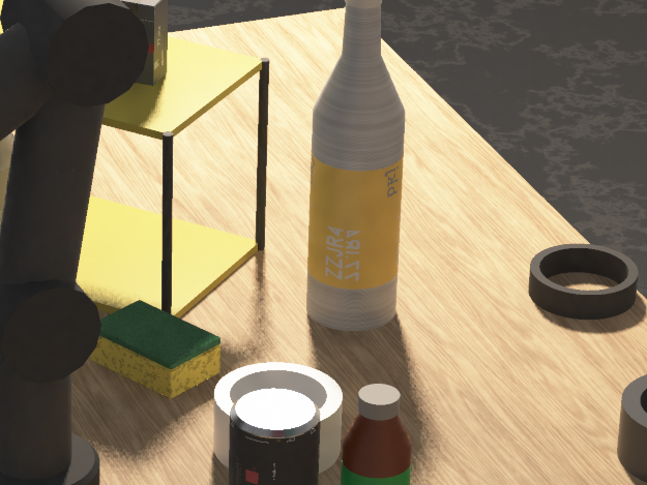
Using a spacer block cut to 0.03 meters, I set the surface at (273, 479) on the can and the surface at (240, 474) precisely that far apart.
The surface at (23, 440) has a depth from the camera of 2.68 meters.
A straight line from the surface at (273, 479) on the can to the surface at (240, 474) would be 0.03 meters long.
